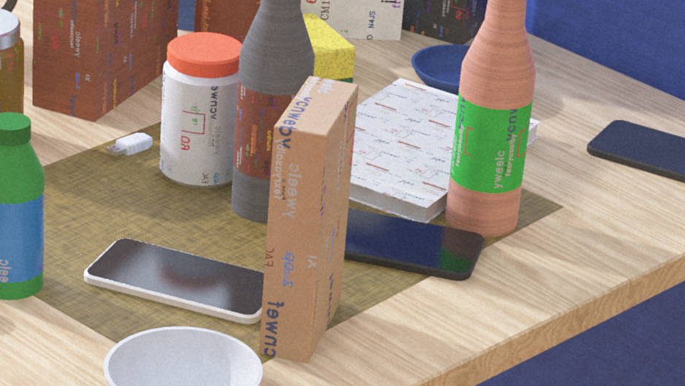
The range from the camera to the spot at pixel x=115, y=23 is 1.8 m.
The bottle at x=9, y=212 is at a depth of 1.5 m.
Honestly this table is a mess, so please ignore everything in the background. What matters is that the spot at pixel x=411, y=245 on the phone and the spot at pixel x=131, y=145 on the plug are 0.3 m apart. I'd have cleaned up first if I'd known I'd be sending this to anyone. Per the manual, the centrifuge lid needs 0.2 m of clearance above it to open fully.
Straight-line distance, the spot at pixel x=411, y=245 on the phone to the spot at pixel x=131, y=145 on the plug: 0.3 m.
